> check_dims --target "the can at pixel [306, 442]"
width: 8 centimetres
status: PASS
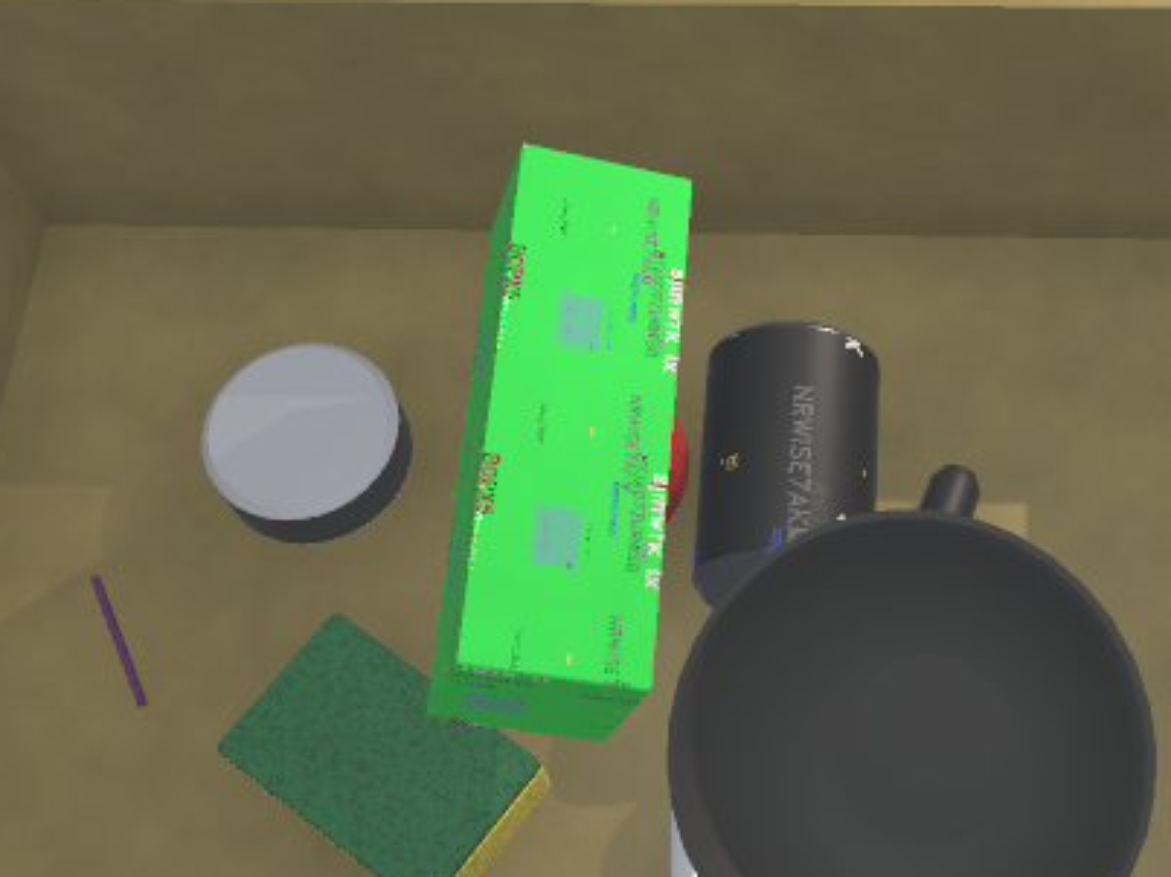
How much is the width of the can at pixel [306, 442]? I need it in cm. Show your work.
Physical size = 8.0 cm (your figure)
Answer: 8.0 cm
